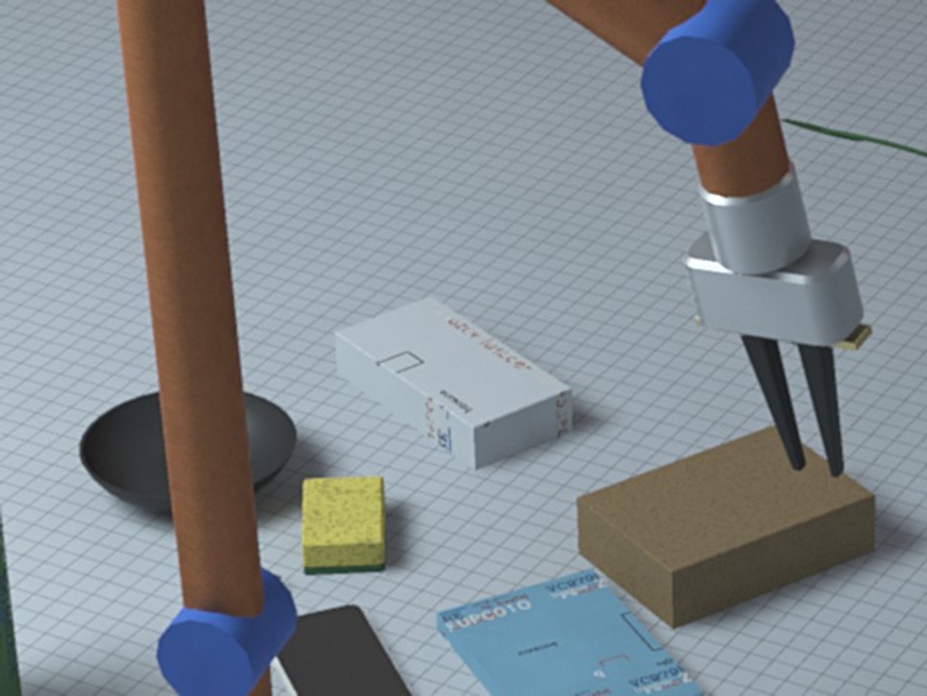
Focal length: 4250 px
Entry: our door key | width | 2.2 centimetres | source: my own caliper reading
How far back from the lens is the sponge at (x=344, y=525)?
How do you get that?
Physical size ≈ 5.7 cm
Edges: (303, 525), (384, 525)
Apparent size = 384 - 303 = 81 px
Depth = focal length * physical size / apparent size = 4250 * 5.7 / 81 = 299.1 cm
